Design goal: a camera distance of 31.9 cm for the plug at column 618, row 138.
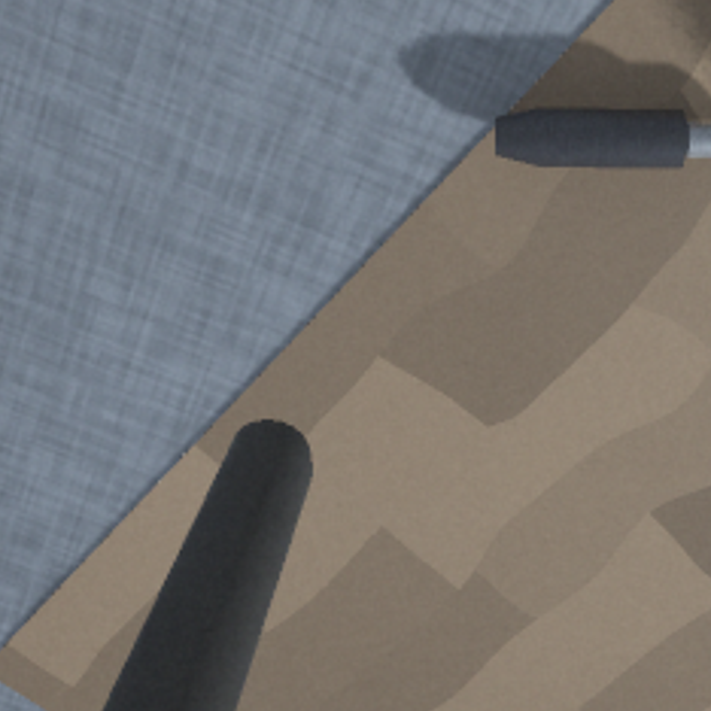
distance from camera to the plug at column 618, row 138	13.6 cm
